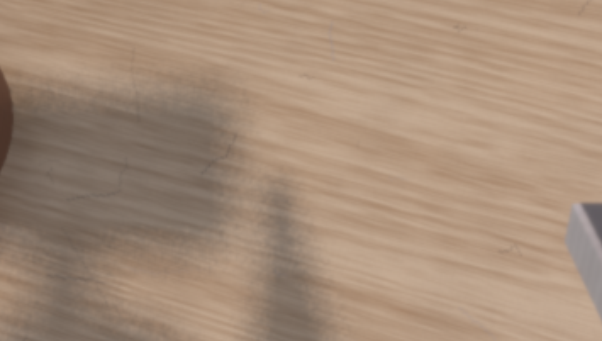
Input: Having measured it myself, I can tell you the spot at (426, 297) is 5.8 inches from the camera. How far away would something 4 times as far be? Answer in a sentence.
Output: It works out to 23.2 inches.
